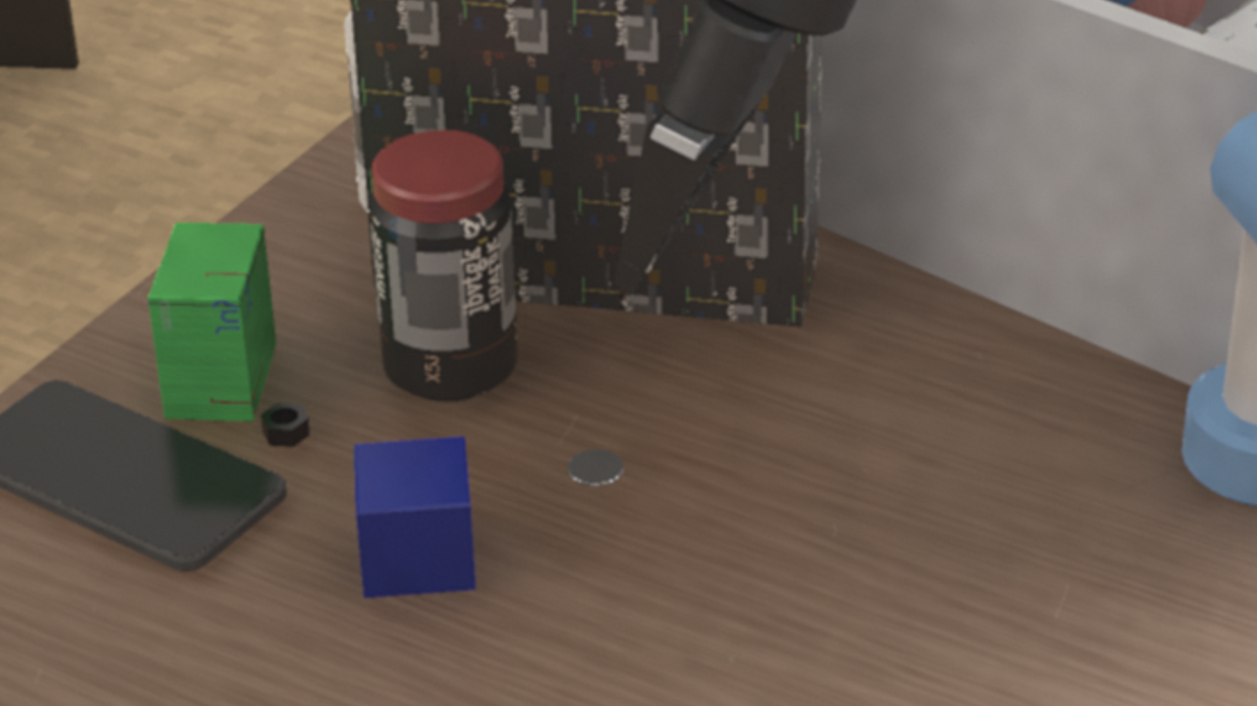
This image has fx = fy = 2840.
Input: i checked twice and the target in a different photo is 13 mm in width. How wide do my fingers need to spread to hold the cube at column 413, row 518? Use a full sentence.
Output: For the cube at column 413, row 518, the width is 46 mm.
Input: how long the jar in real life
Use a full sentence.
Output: The longest visible dimension of the jar is 124 mm.
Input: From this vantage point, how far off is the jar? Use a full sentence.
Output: The jar is at a depth of 1250 mm.
